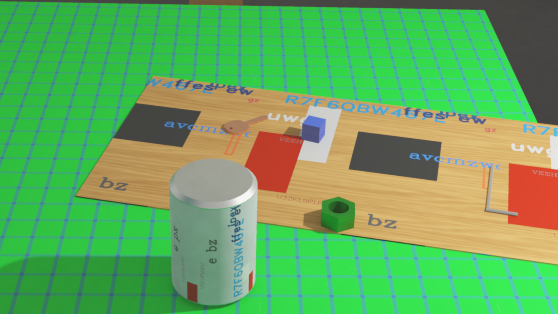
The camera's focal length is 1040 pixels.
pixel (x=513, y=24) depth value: 352 centimetres.
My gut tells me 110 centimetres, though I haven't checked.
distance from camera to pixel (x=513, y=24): 352 centimetres.
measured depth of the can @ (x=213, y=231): 85 centimetres.
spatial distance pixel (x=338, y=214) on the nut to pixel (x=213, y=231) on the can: 18 centimetres.
